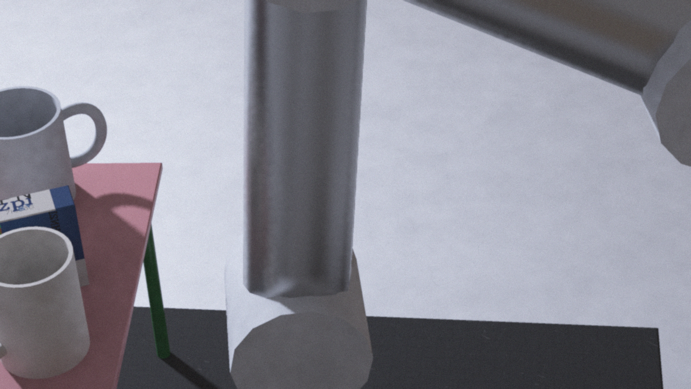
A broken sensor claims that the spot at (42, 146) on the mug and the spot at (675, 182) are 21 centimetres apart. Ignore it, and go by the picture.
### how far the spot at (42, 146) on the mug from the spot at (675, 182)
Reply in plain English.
My estimate is 167.2 centimetres.

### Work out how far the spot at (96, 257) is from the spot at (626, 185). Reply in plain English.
My estimate is 161.6 centimetres.

